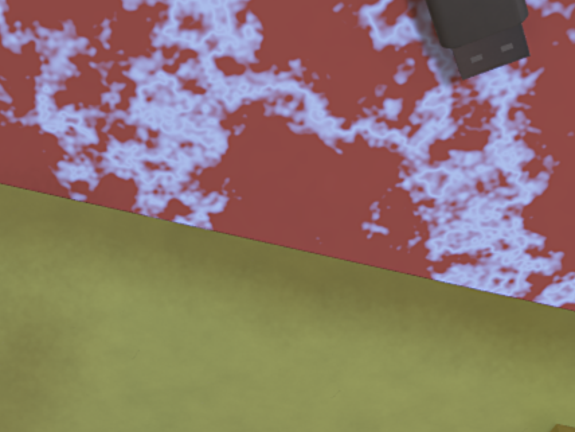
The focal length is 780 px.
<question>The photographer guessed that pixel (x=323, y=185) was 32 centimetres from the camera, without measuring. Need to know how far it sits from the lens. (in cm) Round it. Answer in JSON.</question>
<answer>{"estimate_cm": 21}</answer>
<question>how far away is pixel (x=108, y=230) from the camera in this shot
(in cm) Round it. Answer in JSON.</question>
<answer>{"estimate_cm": 118}</answer>
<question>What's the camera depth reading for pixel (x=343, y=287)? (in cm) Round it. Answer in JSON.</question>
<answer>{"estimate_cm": 126}</answer>
